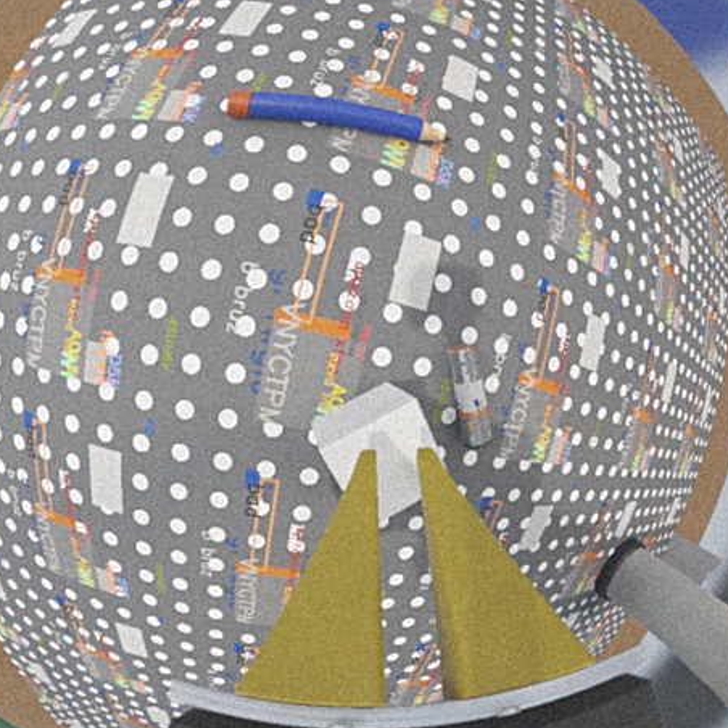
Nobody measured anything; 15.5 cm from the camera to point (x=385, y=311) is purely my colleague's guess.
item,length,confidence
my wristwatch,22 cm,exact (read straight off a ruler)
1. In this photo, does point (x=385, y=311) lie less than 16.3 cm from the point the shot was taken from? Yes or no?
no
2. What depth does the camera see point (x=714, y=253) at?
29.6 cm, roughly.
